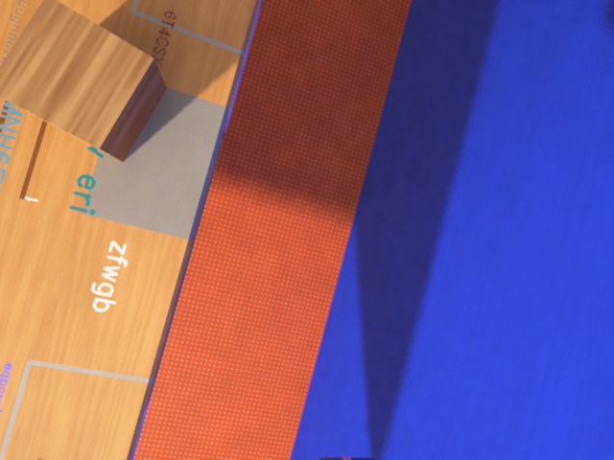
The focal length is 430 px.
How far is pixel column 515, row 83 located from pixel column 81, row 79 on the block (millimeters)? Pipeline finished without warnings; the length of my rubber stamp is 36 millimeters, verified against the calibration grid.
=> 494
